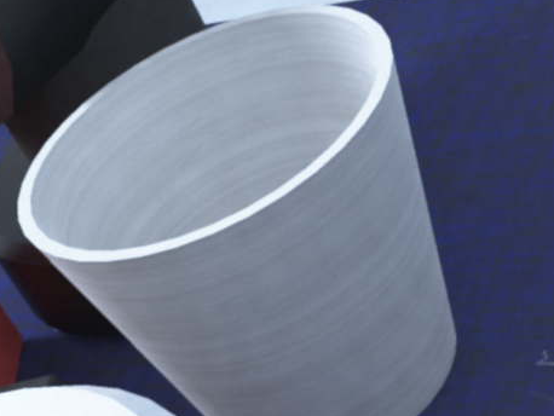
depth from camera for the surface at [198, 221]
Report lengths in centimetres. The camera is 35 cm from the surface at [198, 221].
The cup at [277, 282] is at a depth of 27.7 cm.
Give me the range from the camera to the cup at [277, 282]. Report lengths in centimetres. From what you told me, 27.7 cm.
